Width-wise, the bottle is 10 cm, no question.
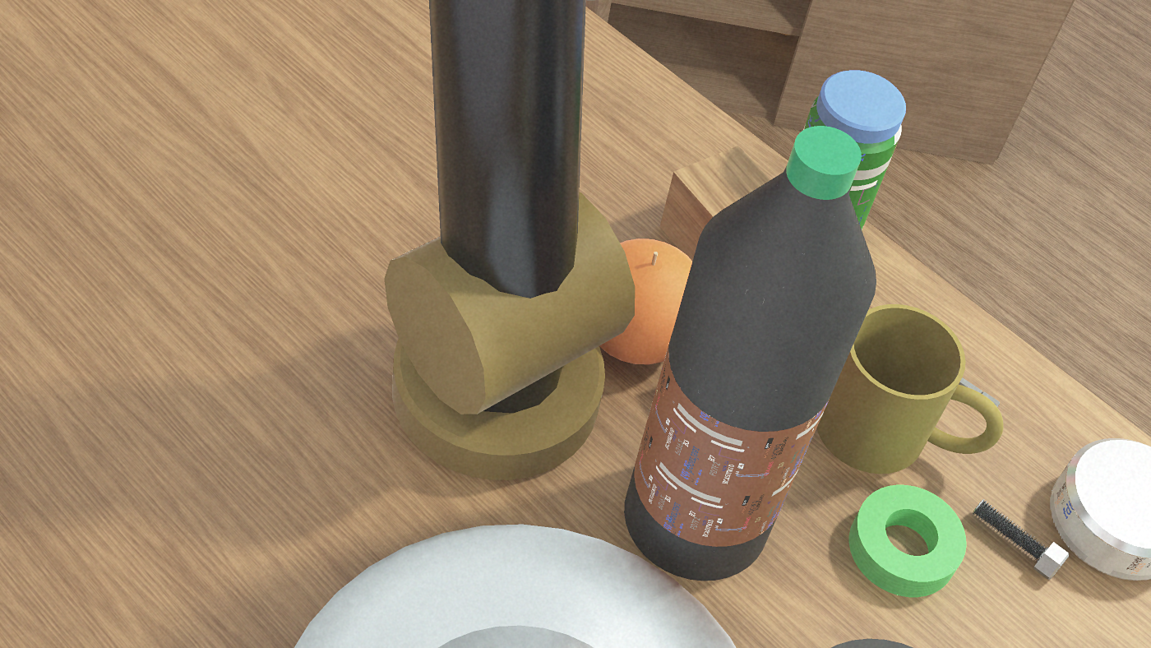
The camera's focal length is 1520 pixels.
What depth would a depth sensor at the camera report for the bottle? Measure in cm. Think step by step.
True size ≈ 10.0 cm, as given
Endpoints: (676, 317), (834, 386)
Apparent size = √((834 − 676)² + (386 − 317)²) = 172 px
Distance = focal length × true size / apparent size = 1520 × 10.0 / 172 = 88.4 cm
